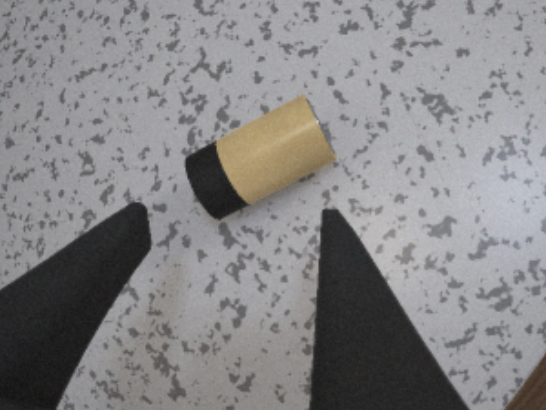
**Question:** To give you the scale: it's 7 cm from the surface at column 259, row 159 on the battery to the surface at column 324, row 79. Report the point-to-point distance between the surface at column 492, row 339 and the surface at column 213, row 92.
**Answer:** 21 cm.

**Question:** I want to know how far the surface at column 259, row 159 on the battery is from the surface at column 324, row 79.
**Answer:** 7 cm.

